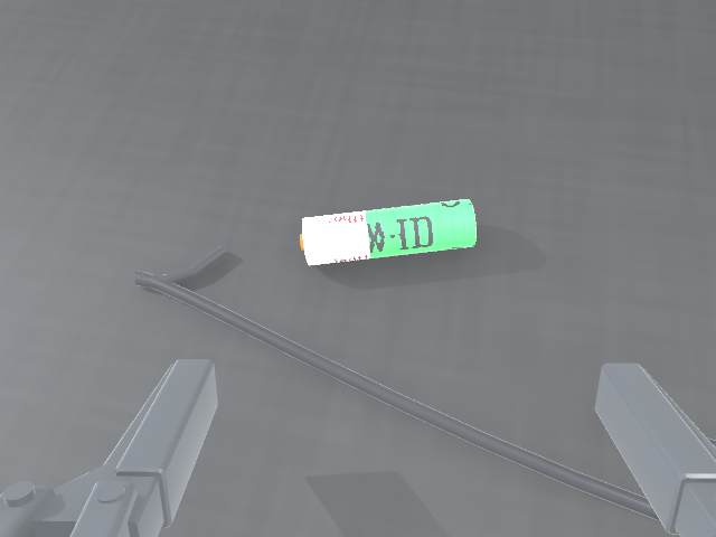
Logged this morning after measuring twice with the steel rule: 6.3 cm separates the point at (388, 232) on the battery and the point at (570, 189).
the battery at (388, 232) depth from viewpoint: 17.9 cm.
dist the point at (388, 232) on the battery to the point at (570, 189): 6.3 cm.
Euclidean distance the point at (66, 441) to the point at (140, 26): 16.9 cm.
